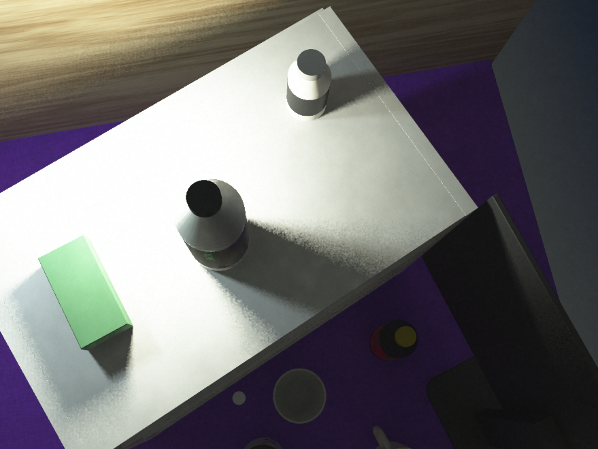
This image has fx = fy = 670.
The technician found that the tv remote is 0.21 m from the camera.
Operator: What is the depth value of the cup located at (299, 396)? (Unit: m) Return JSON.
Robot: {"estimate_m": 1.14}
